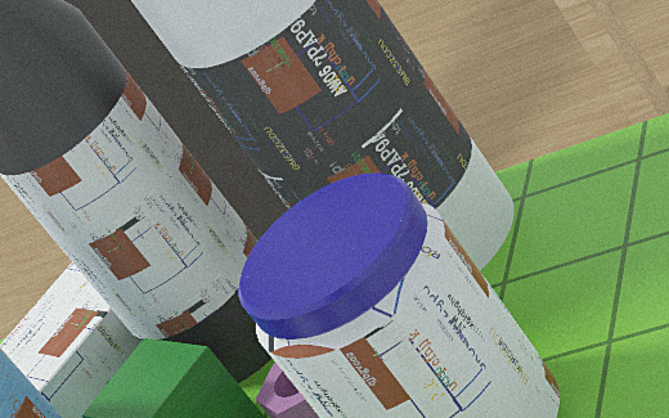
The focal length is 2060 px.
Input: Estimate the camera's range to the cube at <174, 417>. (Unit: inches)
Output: 36 inches
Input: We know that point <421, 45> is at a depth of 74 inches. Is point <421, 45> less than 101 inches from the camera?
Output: yep
